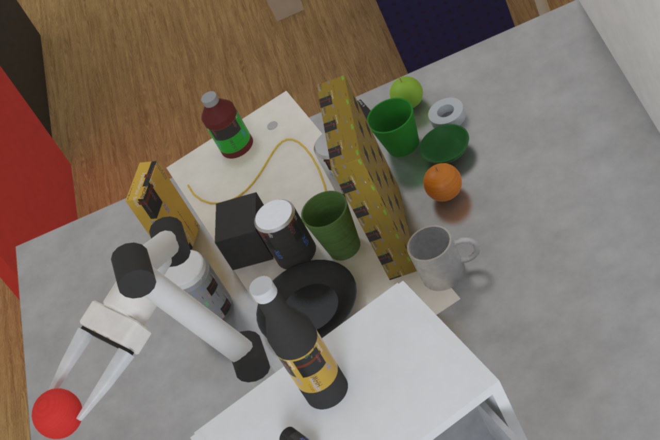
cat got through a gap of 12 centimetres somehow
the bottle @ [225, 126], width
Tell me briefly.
It's about 6 centimetres across.
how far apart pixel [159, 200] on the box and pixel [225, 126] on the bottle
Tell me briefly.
Close to 24 centimetres.
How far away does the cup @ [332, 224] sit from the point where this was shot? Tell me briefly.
It's about 233 centimetres away.
